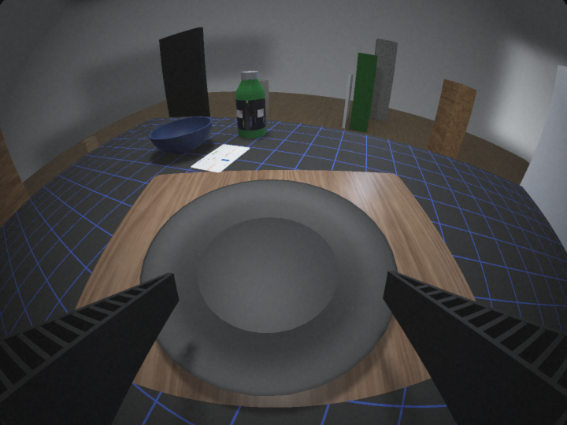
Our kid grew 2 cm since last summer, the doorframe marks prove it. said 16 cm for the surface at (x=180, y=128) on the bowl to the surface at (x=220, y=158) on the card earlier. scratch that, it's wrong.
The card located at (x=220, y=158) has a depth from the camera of 30.9 cm.
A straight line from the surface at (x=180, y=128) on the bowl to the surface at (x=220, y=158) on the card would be 14.3 cm long.
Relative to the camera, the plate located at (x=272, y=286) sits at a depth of 14.9 cm.
